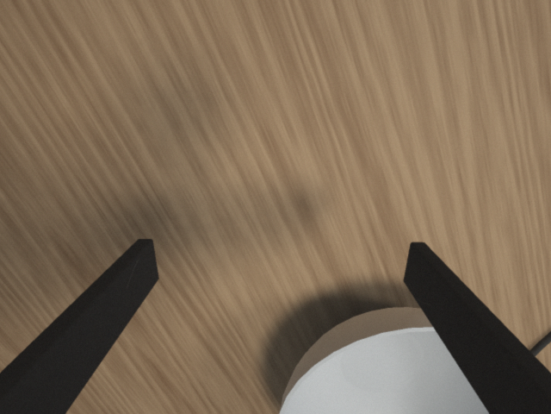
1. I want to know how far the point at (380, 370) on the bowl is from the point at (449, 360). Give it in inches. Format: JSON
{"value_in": 2.3}
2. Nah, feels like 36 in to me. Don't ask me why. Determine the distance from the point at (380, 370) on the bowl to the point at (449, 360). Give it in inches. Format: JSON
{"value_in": 2.3}
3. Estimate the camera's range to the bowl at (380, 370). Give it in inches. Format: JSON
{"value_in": 10.1}
